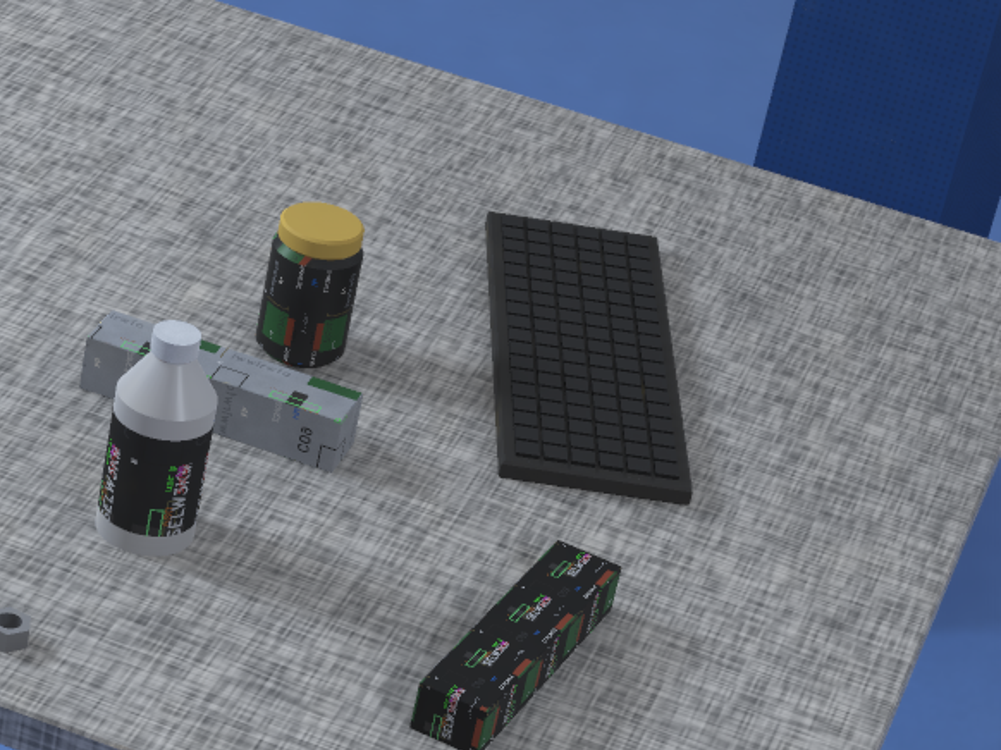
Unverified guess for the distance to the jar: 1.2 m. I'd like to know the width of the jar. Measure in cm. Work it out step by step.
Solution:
Distance from the camera ≈ 244.3 cm
Edge pixels: (267, 277), (355, 293)
Size in the image = √((355 − 267)² + (293 − 277)²) = 89 px
Focal length ≈ 3580 px
Physical size = distance from the camera × size in the image / focal length = 244.3 × 89 / 3580 = 6.1 cm
